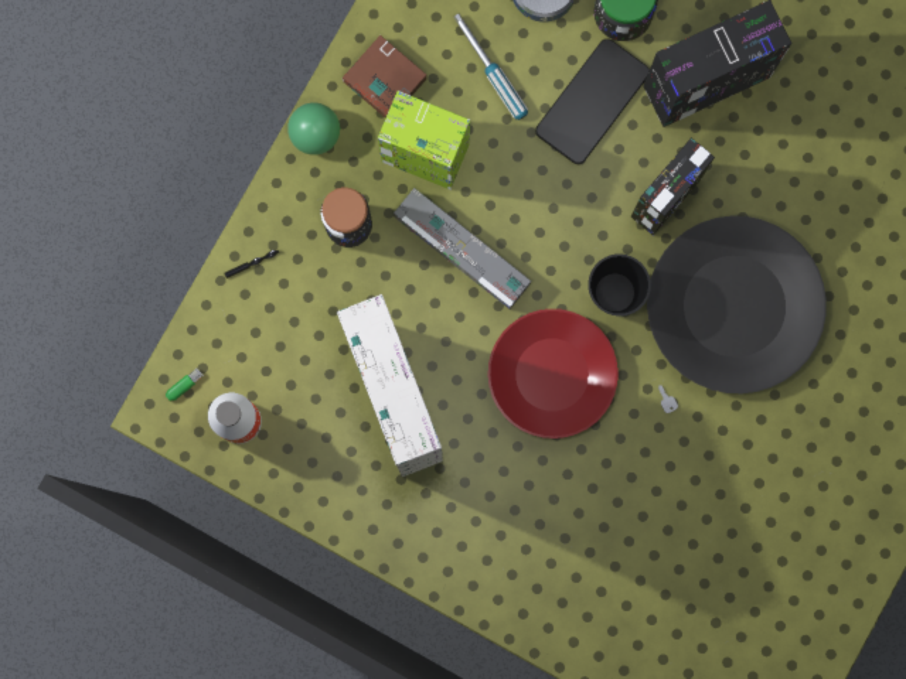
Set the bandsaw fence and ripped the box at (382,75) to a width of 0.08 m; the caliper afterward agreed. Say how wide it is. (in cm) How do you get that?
Physical size ≈ 8.0 cm (given)
No estimate is needed, so the answer is 8.0 cm.
